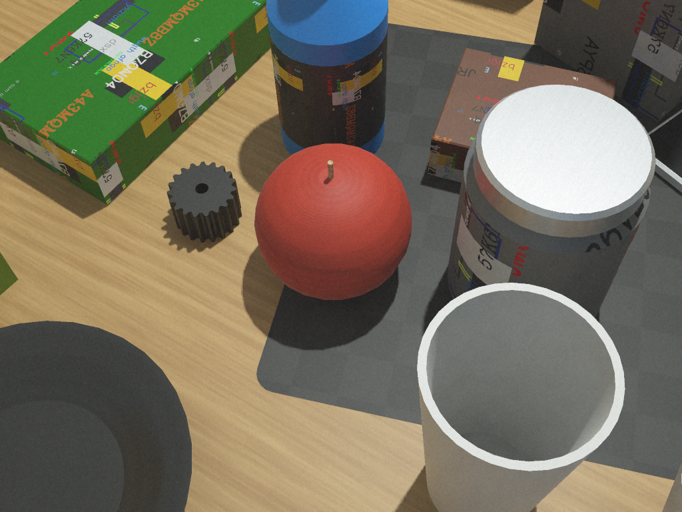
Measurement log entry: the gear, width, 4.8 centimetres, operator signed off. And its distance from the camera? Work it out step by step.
Actual size ≈ 4.8 cm, as given
Opposite edges: (171, 209), (238, 195)
Size in the image = sqrt((238 - 171)^2 + (209 - 195)^2) = 68 px
Focal length ≈ 840 px
Distance from the camera = focal length * actual size / size in the image = 840 * 4.8 / 68 = 59.3 cm
